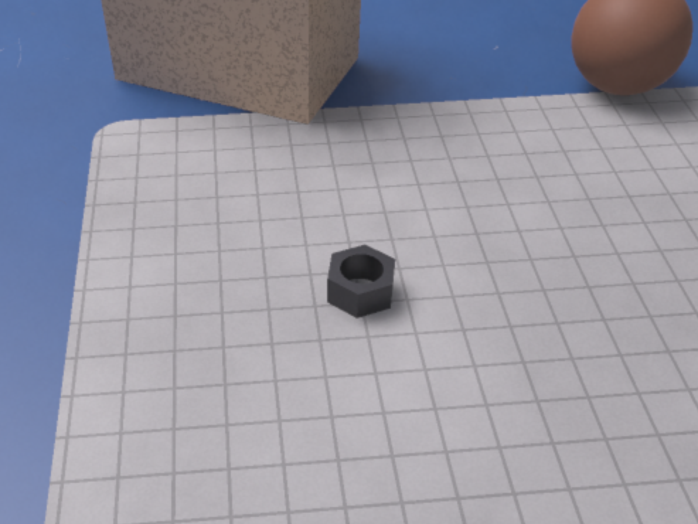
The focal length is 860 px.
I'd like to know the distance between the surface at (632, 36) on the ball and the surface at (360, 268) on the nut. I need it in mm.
139 mm.
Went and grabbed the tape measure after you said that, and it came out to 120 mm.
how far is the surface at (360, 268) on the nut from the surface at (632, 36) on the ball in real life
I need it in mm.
120 mm.
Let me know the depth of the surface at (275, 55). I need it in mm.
273 mm.
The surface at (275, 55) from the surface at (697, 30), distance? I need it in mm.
168 mm.
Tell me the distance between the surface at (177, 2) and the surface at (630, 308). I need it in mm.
164 mm.
